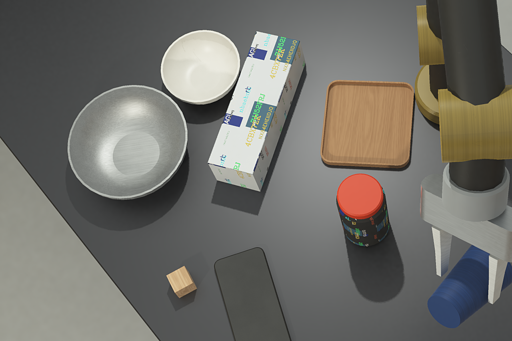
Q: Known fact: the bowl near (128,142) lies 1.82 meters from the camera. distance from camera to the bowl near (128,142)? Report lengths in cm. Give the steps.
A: Depth = 182.0 cm, as given
There's nothing to calculate: the depth is 182.0 cm.
